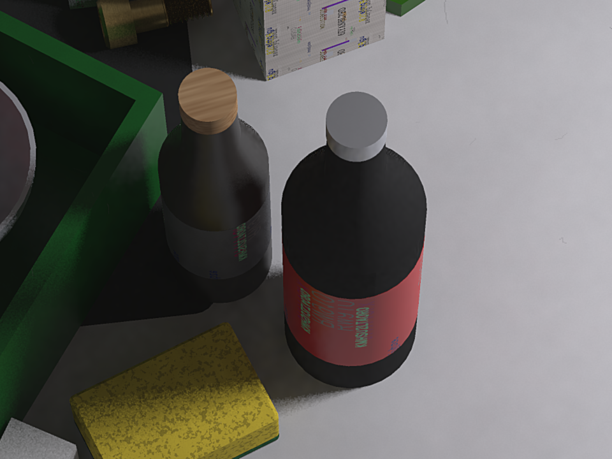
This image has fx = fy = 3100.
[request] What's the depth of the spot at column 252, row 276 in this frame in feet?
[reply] Approx. 5.8 ft
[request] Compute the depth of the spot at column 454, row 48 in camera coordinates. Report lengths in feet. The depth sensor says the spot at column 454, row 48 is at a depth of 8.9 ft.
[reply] 8.9 ft
